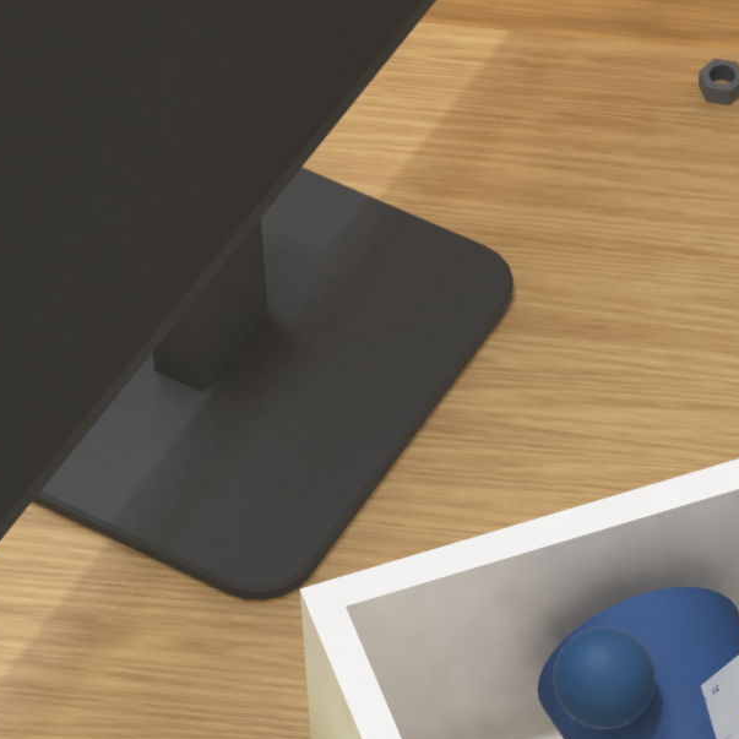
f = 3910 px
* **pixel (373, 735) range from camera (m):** 1.48
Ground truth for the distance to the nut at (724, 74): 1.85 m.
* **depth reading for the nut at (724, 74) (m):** 1.85
